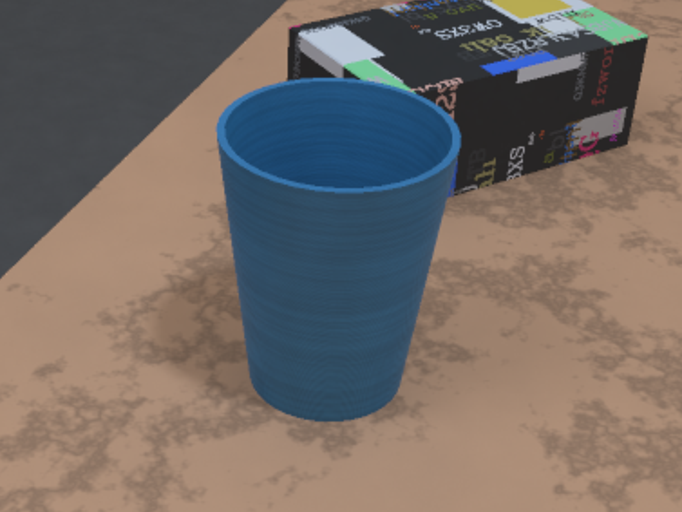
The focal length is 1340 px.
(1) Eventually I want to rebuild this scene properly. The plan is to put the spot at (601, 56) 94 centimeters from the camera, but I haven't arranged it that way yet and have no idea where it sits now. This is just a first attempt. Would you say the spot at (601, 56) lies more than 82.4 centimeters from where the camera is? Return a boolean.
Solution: false
